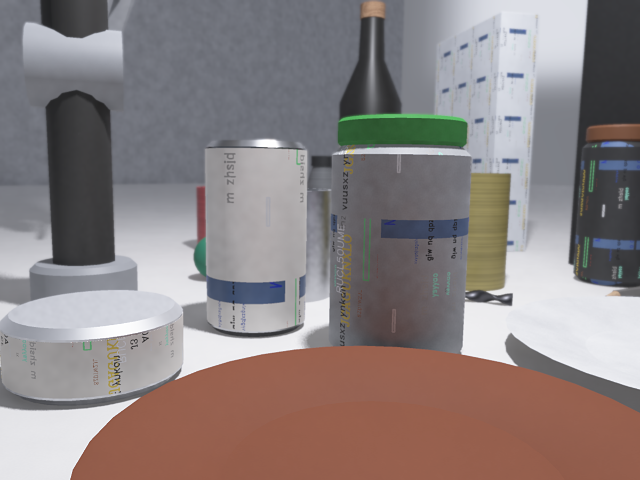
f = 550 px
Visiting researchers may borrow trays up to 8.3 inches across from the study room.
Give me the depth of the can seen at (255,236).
Looks like 13.2 inches.
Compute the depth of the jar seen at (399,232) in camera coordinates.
It's about 11 inches away.
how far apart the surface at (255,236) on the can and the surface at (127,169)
127.6 inches or so.
